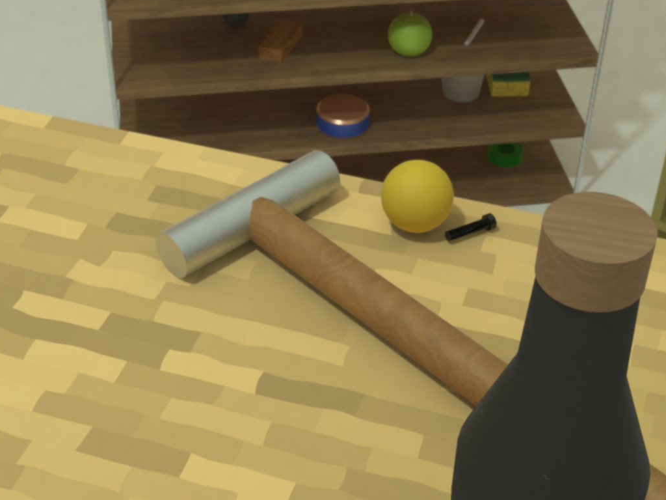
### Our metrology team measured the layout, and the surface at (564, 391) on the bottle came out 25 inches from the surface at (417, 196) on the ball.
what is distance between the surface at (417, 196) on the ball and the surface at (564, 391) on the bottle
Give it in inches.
25 inches

